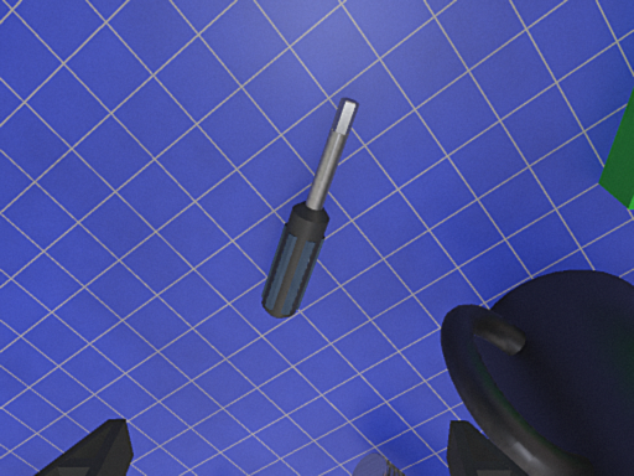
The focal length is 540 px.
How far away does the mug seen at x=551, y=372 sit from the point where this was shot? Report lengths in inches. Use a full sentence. The mug seen at x=551, y=372 sits 6.4 inches from the camera.
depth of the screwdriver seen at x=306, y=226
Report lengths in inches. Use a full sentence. The screwdriver seen at x=306, y=226 sits 6.9 inches from the camera.
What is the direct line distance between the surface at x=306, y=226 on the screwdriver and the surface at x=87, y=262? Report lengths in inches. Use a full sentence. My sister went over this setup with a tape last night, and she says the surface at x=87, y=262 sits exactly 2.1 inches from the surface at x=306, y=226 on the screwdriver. Taking depth into account, the surface at x=306, y=226 on the screwdriver and the surface at x=87, y=262 are 2.1 inches apart.
